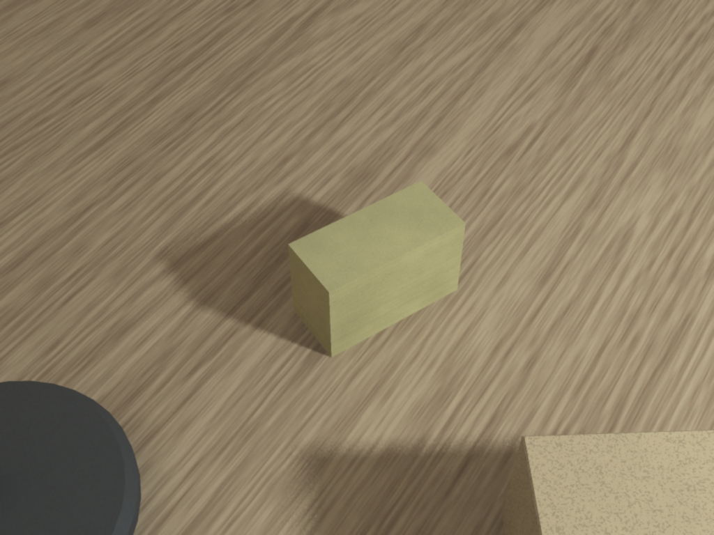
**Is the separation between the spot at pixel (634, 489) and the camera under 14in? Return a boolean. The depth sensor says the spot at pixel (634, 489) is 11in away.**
True

